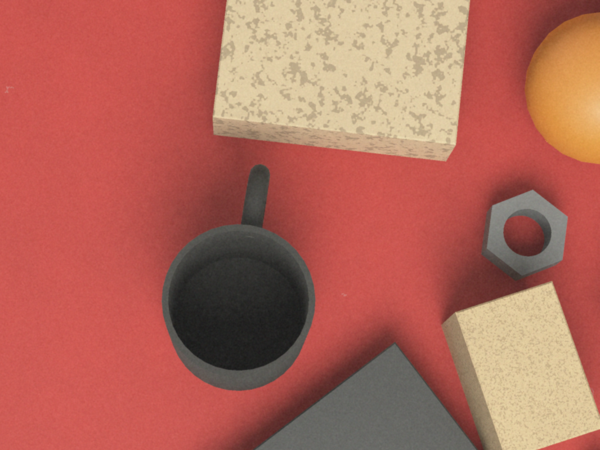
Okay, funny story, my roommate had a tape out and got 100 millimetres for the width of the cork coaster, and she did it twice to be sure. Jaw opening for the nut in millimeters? about 44 millimetres
